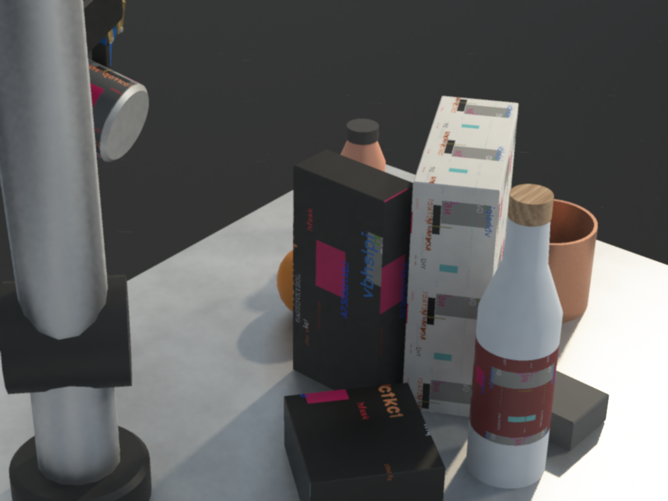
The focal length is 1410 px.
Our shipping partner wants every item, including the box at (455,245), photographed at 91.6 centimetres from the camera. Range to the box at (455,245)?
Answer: 104.7 centimetres.
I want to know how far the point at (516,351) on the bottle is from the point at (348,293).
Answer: 16.4 centimetres.
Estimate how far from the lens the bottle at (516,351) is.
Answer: 98.5 centimetres.
